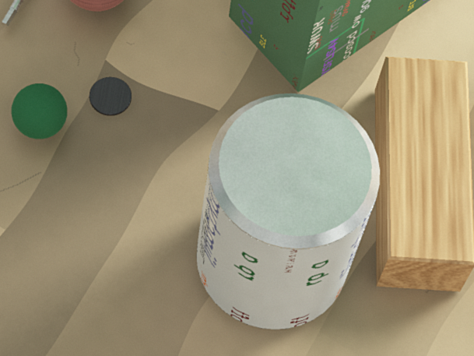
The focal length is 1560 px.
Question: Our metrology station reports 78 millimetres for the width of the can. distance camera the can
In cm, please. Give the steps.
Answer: Physical size ~ 7.8 cm (from the question)
Edge pixels: (203, 200), (365, 223)
Apparent size = sqrt((365 - 203)**2 + (223 - 200)**2) = 164 px
Distance from the camera = focal length * physical size / apparent size = 1560 * 7.8 / 164 = 74.2 cm
